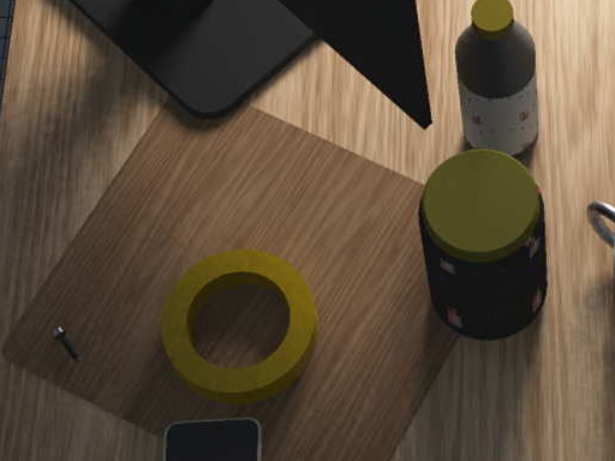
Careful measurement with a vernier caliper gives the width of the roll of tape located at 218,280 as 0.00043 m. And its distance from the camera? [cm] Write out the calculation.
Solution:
0.00043 m can't be right, so I'll go by the picture.
Real size ≈ 11.0 cm
Edge pixels: (170, 356), (311, 296)
Apparent size = sqrt((311 - 170)^2 + (356 - 296)^2) = 153 px
Focal length ≈ 2110 px
Distance from the camera = focal length * real size / apparent size = 2110 * 11.0 / 153 = 151.7 cm
